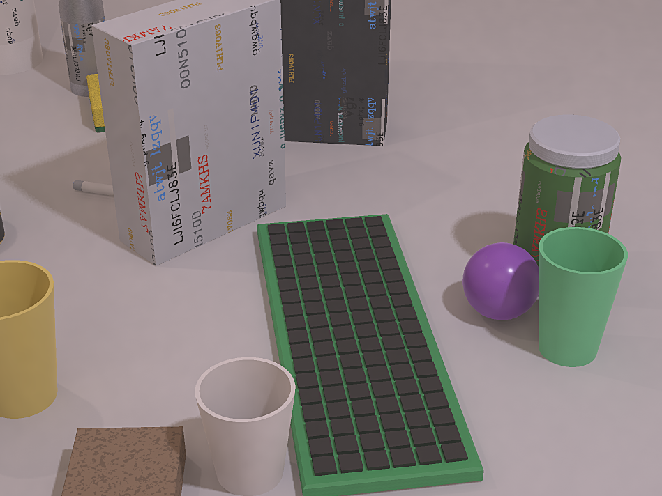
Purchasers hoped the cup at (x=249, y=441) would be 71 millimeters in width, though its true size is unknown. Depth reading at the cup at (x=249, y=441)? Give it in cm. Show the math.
Physical size ≈ 6.1 cm
Edges: (202, 419), (289, 432)
Size in pixels = sqrt((289 - 202)^2 + (432 - 419)^2) = 88 px
Focal length ≈ 1080 px
Depth = focal length * physical size / size in pixels = 1080 * 6.1 / 88 = 74.9 cm
